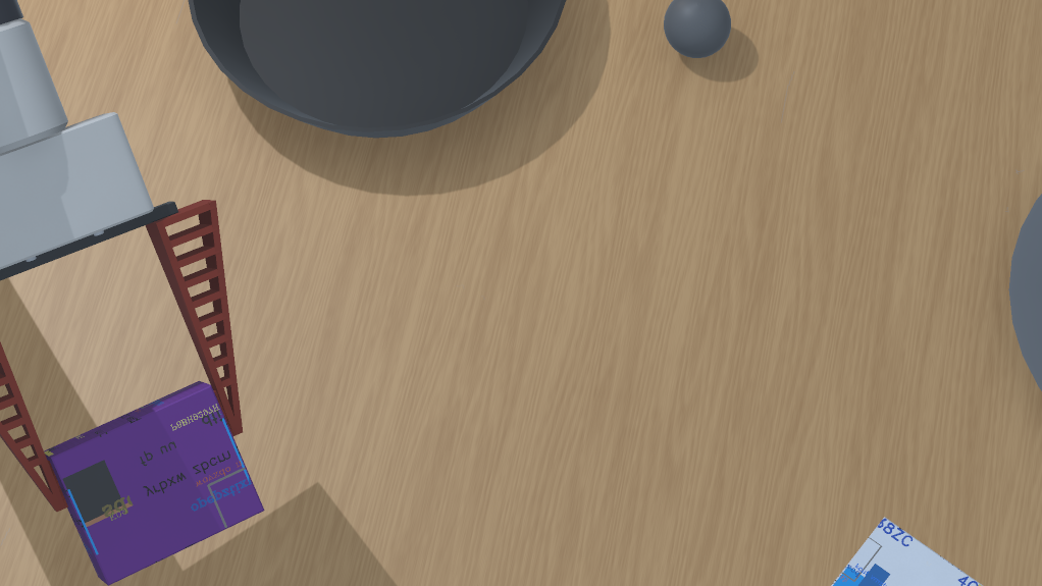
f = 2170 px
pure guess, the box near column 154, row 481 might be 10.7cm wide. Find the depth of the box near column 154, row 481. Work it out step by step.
Actual span: about 8.5 cm
Endpoints: (72, 520), (235, 446)
Span in pixels = sqrt((235 - 72)^2 + (520 - 446)^2) = 179 px
Depth = focal length * actual span / span in pixels = 2170 * 8.5 / 179 = 103.0 cm
